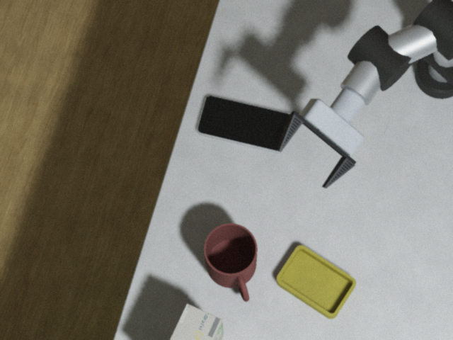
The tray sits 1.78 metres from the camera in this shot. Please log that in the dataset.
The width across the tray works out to 0.08 metres.
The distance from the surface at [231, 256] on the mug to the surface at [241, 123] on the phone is 0.24 metres.
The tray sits 1.78 metres from the camera.
